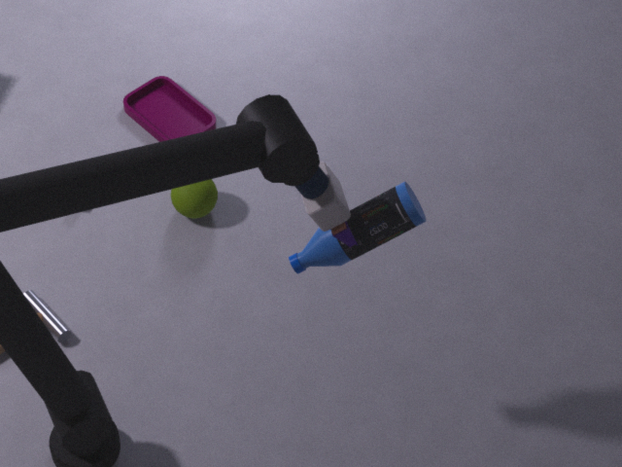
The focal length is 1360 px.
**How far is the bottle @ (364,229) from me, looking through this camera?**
201 cm

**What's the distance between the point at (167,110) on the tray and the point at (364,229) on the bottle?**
75 cm

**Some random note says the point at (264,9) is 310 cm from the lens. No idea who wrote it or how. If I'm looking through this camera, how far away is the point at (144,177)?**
174 cm

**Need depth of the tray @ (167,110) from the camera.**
263 cm

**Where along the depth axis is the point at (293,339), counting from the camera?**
231 cm

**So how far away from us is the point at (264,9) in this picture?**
282 cm

